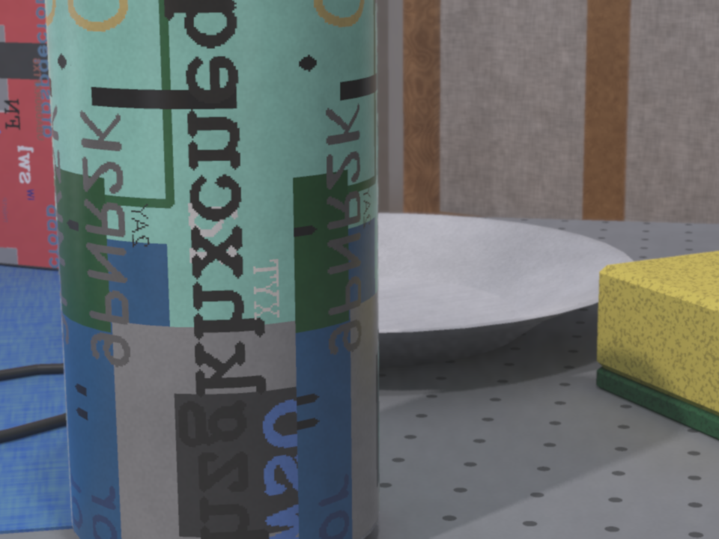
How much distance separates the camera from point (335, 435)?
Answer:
Around 309 mm
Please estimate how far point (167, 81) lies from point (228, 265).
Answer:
Around 36 mm
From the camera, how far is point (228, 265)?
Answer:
Around 291 mm
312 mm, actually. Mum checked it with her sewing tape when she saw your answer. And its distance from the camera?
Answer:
312 mm
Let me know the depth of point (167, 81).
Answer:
Around 304 mm
